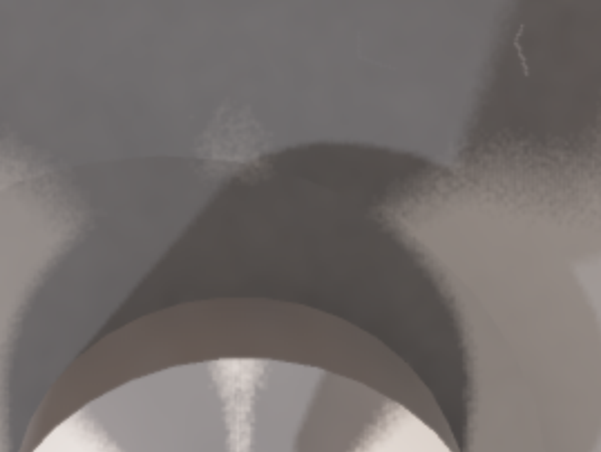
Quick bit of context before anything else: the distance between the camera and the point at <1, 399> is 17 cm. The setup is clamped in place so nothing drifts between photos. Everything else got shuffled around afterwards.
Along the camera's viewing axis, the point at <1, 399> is 17 cm out.
